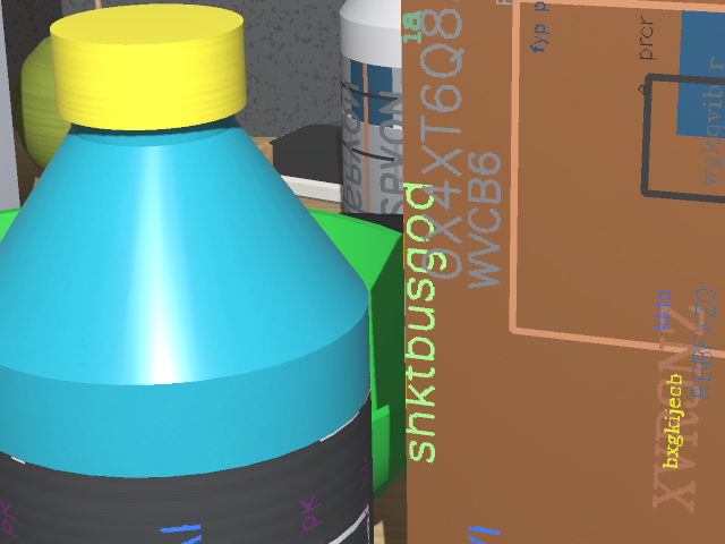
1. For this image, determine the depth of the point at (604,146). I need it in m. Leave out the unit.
0.262
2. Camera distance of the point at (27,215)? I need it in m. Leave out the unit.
0.271
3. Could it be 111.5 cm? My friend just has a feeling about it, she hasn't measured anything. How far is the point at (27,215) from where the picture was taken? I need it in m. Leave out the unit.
0.271
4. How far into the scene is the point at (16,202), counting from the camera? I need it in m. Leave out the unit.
0.622
